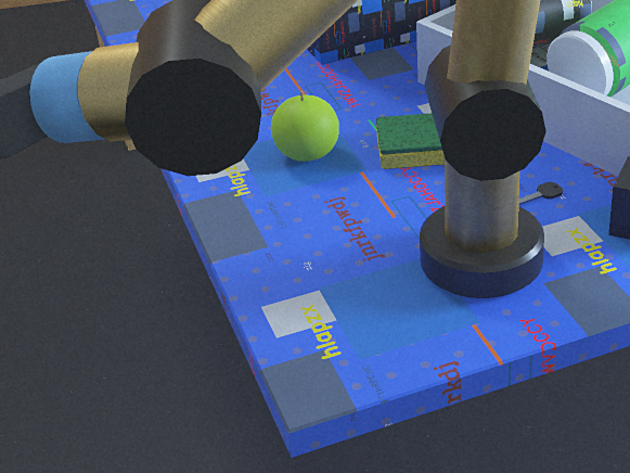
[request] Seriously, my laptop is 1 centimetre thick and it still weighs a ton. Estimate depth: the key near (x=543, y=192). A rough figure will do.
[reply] 104 centimetres
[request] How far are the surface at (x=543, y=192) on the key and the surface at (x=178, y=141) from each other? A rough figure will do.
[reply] 47 centimetres
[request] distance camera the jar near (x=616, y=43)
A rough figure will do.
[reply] 109 centimetres
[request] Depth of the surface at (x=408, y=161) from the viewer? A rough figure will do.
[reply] 110 centimetres
